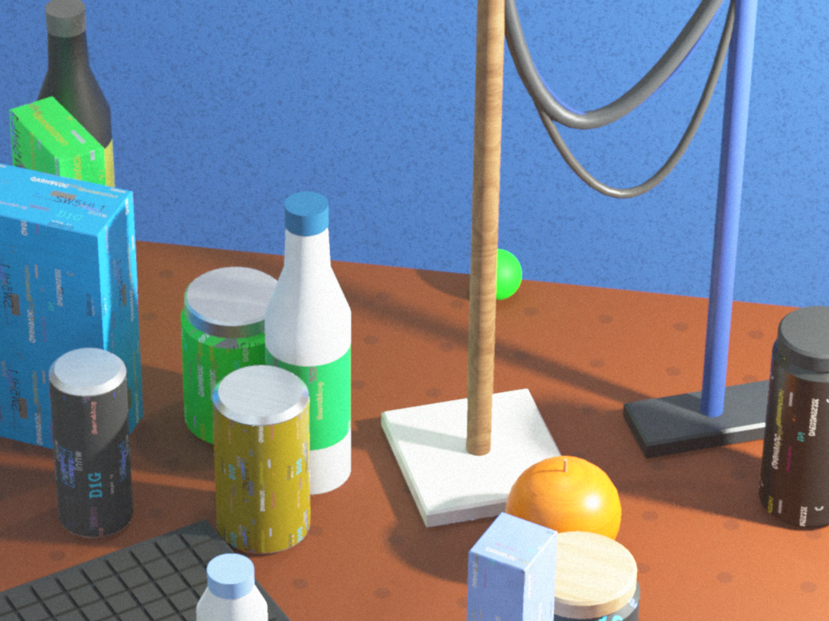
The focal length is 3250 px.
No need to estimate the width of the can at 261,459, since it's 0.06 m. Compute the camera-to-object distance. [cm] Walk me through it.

Physical size ≈ 6.0 cm (given)
Endpoints: (215, 461), (309, 458)
Size in the image = √((309 − 215)² + (461 − 458)²) = 94 px
Depth = focal length × physical size / size in the image = 3250 × 6.0 / 94 = 207.4 cm
